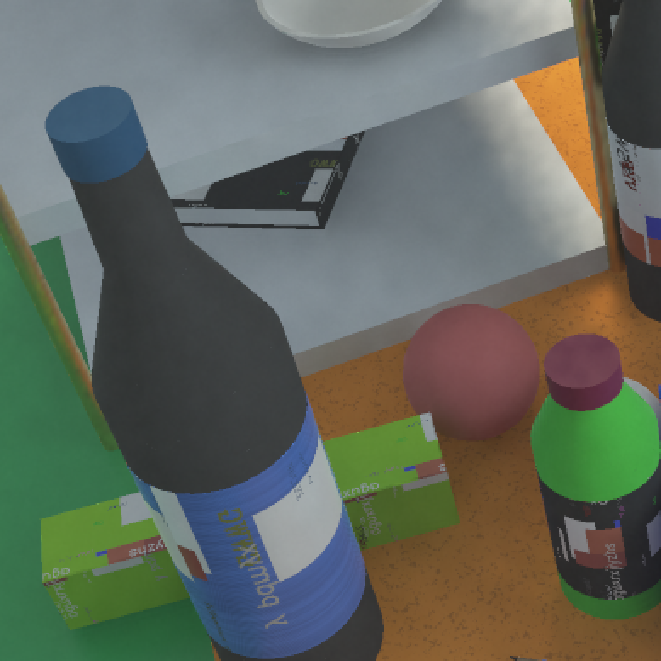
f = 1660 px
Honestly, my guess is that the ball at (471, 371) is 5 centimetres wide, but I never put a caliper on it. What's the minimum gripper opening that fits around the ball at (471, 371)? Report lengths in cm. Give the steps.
Distance ≈ 79.4 cm
Edge pixels: (423, 324), (519, 420)
Apparent span = sqrt((519 - 423)^2 + (420 - 324)^2) = 136 px
Real span = distance * apparent span / focal length = 79.4 * 136 / 1660 = 6.5 cm
